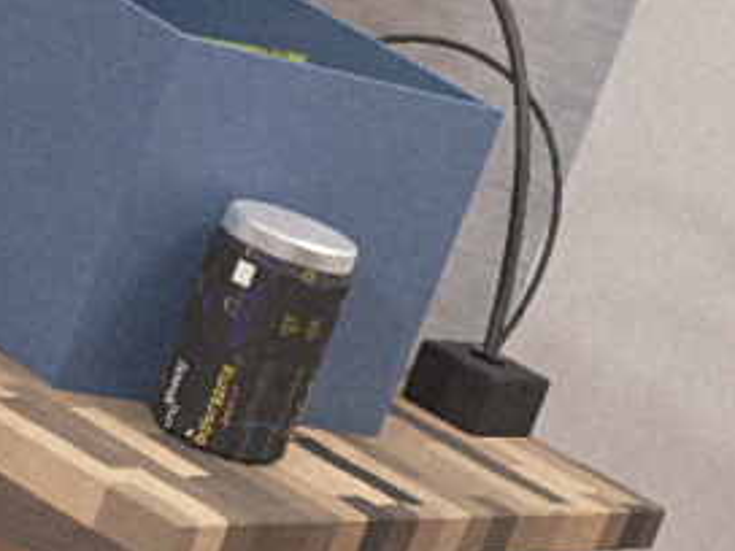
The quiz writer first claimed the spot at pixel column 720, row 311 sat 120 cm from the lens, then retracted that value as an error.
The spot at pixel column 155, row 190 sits 227 cm from the camera.
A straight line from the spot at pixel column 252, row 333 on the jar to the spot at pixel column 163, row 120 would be 13 cm long.
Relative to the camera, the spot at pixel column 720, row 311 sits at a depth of 423 cm.
